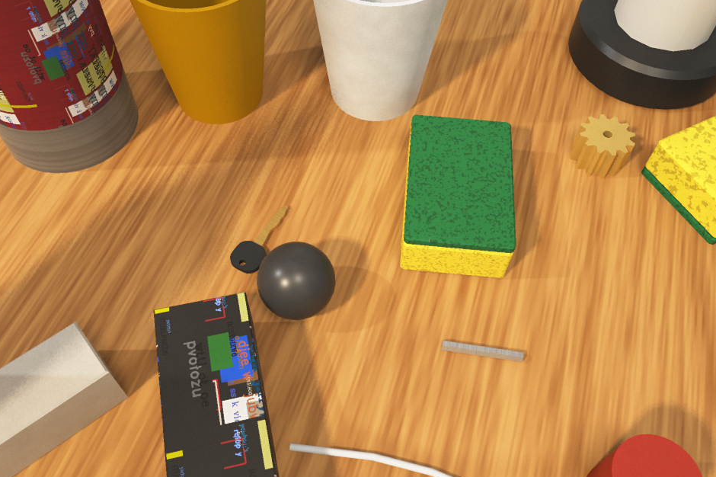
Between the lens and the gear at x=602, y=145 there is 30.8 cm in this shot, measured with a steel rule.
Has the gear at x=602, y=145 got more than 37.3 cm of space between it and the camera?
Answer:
No
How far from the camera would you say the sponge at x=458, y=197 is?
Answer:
28 cm
